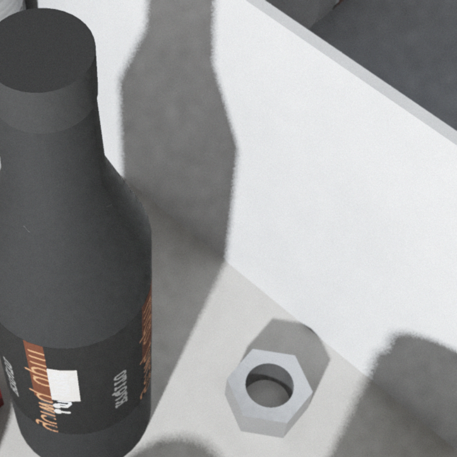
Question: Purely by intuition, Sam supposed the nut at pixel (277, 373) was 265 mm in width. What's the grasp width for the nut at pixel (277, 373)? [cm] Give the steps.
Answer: Depth ≈ 47.1 cm
Edges: (226, 386), (310, 400)
Size in the image = √((310 − 226)² + (400 − 386)²) = 85 px
Focal length ≈ 1100 px
Actual size = depth × size in the image ÷ focal length = 47.1 × 85 ÷ 1100 = 3.6 cm
